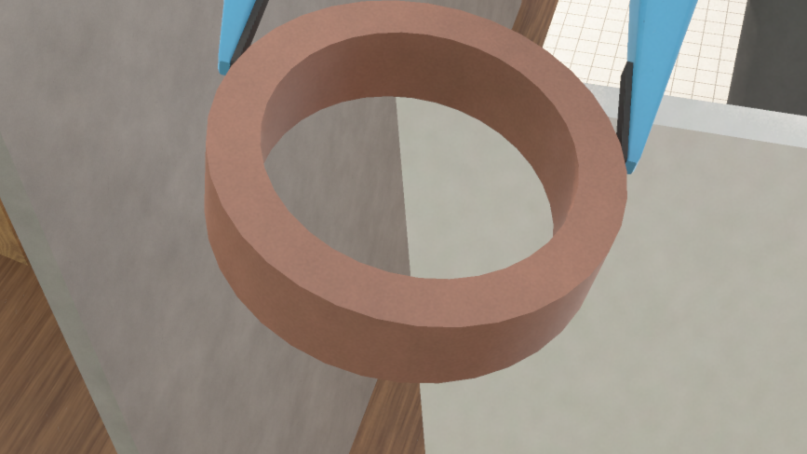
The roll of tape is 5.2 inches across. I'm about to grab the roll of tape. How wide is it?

5.2 inches

